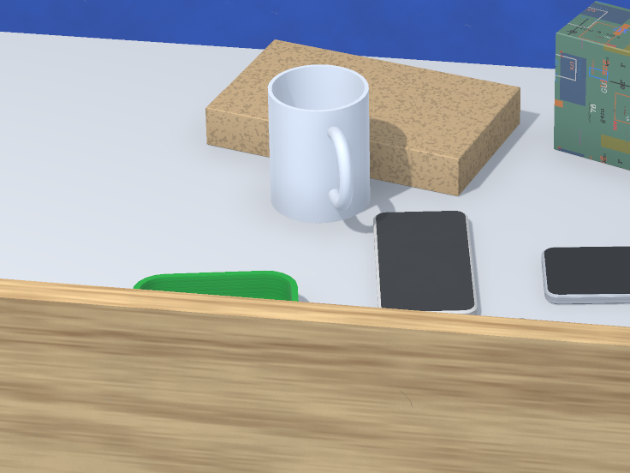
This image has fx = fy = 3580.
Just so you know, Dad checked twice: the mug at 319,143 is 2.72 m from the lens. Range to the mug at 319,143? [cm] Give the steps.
Distance ≈ 272.0 cm (from the question)
So the depth is 272.0 cm.
